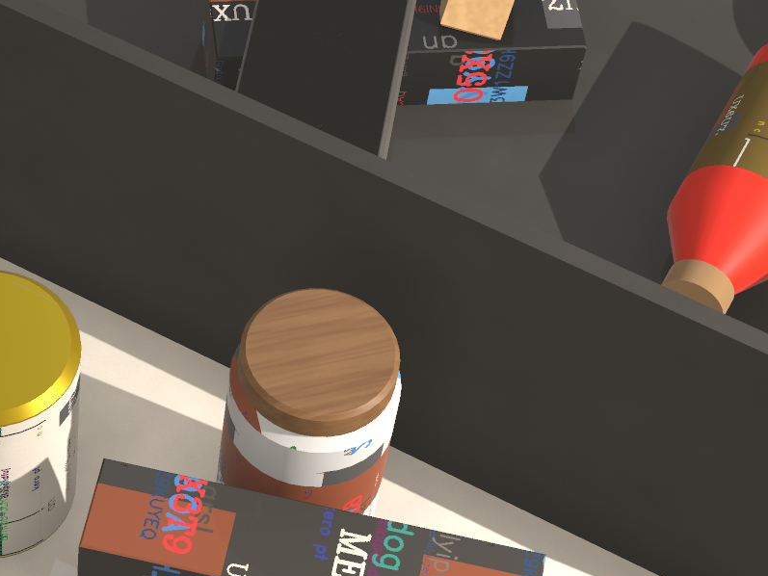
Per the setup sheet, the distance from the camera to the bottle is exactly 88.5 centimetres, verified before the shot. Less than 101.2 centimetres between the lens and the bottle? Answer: yes
